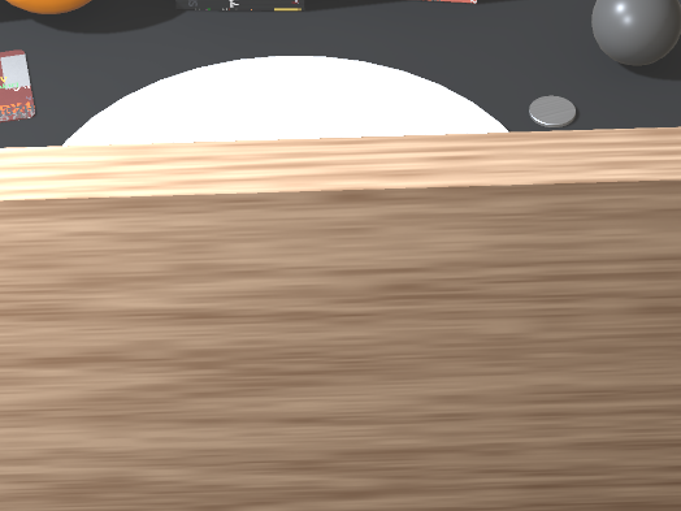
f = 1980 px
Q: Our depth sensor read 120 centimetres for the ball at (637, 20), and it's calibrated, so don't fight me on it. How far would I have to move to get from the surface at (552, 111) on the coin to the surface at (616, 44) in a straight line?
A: 5.7 centimetres.
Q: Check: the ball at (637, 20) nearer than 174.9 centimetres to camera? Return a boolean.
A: True
